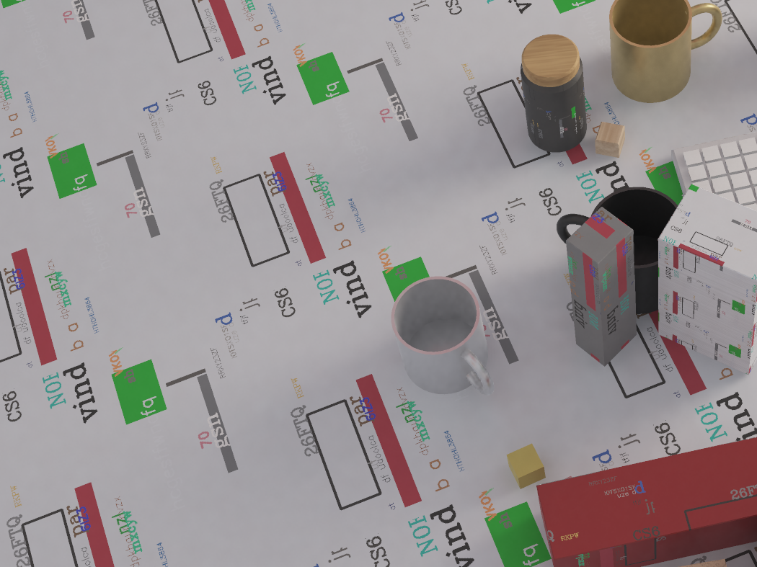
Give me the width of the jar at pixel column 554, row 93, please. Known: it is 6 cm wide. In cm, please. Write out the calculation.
Physical span = 6.0 cm (your figure)
Answer: 6.0 cm
